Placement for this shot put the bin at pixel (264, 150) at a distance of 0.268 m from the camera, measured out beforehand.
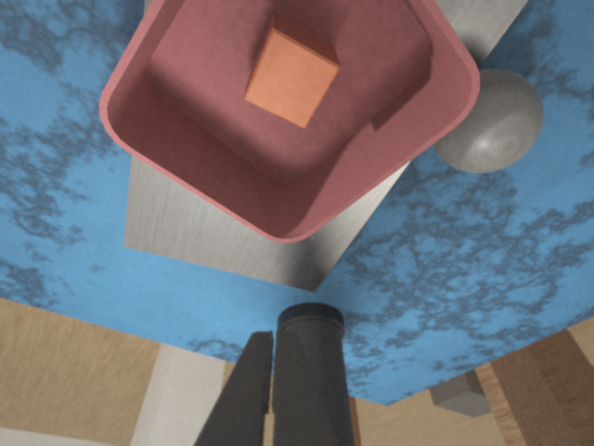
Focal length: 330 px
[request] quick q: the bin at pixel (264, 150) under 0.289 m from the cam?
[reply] Yes.
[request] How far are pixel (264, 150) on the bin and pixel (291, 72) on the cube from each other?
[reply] Straight line: 0.088 m.
